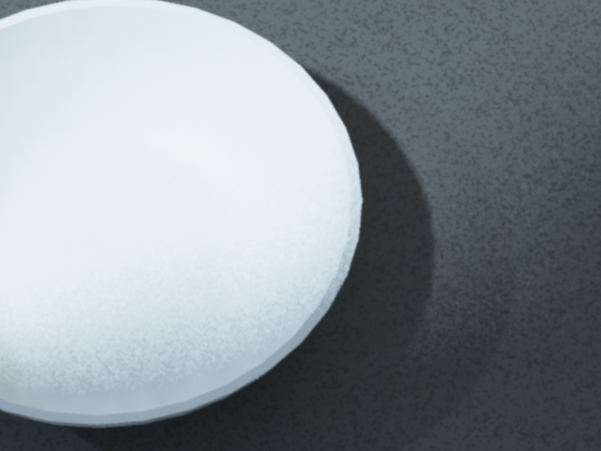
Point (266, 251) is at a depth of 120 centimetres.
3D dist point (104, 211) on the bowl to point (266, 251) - 5.8 centimetres.
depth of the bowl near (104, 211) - 121.5 centimetres.
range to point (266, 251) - 120 centimetres.
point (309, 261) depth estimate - 118.3 centimetres.
